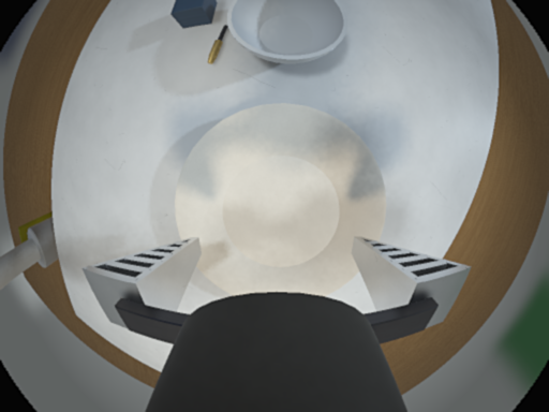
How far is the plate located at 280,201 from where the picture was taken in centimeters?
The camera is 15.3 centimeters from the plate located at 280,201.
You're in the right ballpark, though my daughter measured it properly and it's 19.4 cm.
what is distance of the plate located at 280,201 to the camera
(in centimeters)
19.4 centimeters from the camera.
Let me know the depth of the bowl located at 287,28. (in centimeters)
It's 14.2 centimeters away.
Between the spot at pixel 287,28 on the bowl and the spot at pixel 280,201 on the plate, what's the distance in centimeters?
It comes to 18.6 centimeters.
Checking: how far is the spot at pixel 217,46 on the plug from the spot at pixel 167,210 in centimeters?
18.9 centimeters
